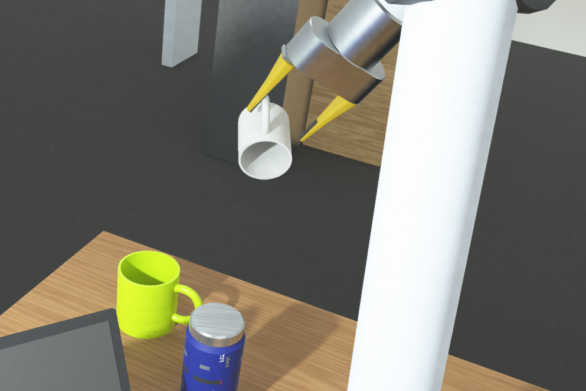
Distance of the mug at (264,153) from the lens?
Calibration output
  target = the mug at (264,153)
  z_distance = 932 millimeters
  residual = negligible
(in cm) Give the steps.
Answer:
Depth = 93.2 cm (as stated)
So the depth is 93.2 cm.
